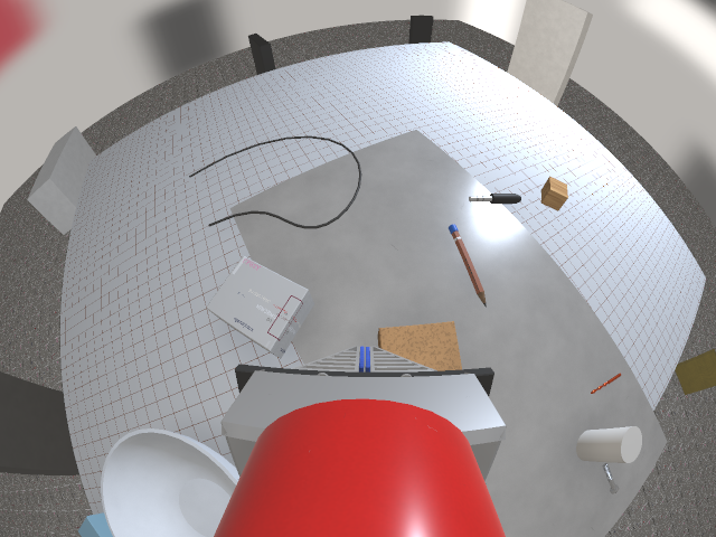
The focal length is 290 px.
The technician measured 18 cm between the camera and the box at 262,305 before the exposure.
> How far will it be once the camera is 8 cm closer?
Going by the figure you gave, it's 10 cm.
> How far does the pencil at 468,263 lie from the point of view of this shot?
Depth: 21.6 cm.
